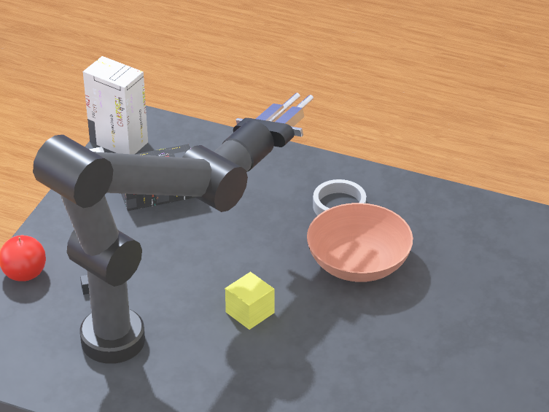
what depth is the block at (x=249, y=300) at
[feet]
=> Depth: 8 ft.
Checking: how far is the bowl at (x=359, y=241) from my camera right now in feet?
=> Around 9 ft.
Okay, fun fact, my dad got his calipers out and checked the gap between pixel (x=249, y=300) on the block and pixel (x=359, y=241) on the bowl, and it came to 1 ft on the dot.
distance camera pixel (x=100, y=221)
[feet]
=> The camera is 8 ft from pixel (x=100, y=221).
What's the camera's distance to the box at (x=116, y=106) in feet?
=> It's 10 ft away.
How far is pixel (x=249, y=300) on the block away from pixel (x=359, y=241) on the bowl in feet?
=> The answer is 1 ft.
